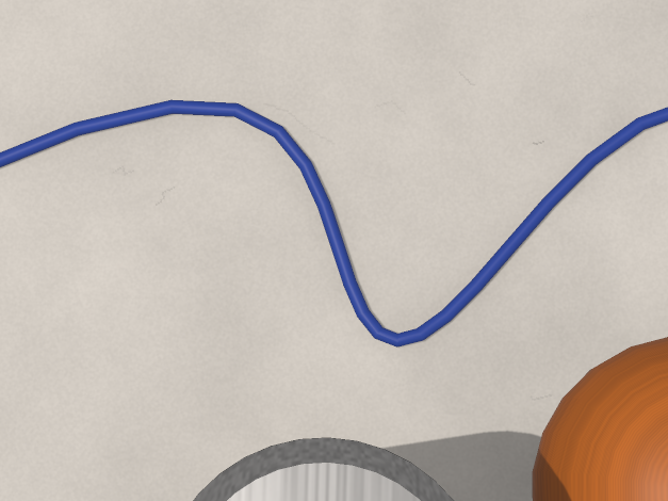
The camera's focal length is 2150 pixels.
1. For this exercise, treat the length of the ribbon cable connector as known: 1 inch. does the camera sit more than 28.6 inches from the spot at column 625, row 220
No
